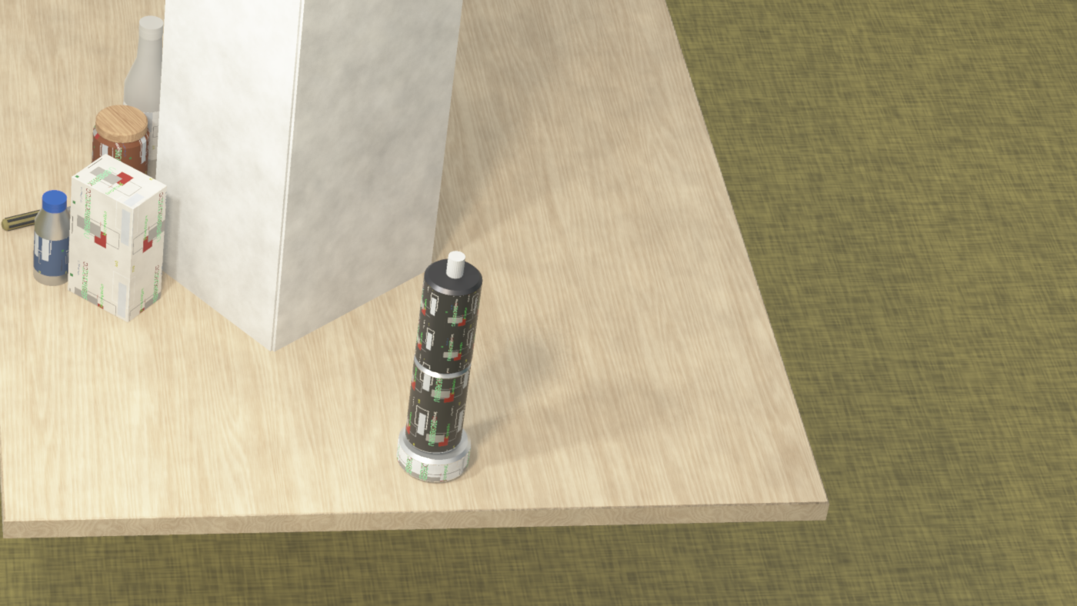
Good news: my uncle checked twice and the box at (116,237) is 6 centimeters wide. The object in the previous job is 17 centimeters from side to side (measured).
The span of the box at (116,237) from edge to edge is 6 centimeters.
